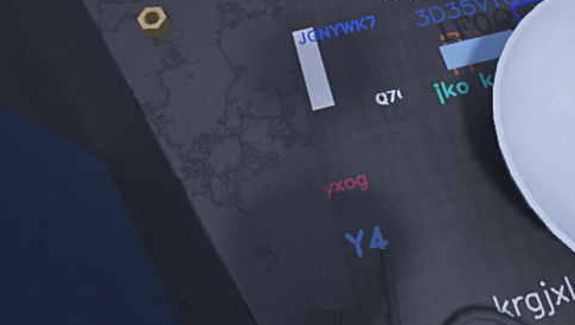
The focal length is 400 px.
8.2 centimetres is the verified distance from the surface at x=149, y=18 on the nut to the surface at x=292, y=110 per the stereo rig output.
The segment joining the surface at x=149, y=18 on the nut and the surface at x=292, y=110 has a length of 8.2 centimetres.
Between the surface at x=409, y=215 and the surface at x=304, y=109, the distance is 6.2 centimetres.
